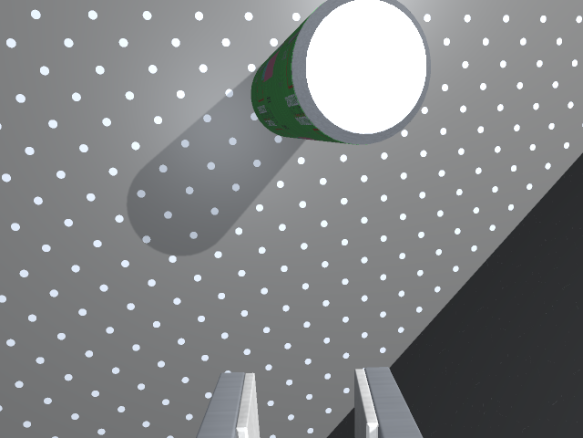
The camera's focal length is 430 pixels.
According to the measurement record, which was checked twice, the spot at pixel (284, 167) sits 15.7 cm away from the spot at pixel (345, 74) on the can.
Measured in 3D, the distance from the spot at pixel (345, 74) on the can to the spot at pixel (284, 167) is 15.7 cm.
